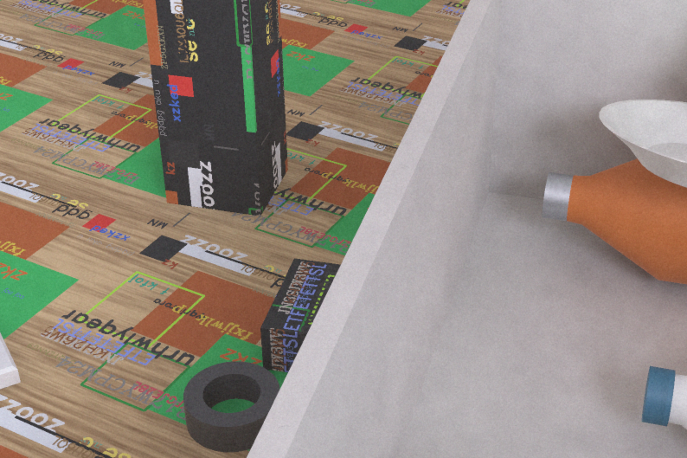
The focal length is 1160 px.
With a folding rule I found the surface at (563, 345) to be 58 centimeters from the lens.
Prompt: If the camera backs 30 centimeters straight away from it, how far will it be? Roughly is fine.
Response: 88 centimeters.

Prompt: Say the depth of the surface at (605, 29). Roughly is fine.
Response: 62 centimeters.

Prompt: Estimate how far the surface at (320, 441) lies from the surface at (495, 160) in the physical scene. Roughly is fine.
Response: 35 centimeters.

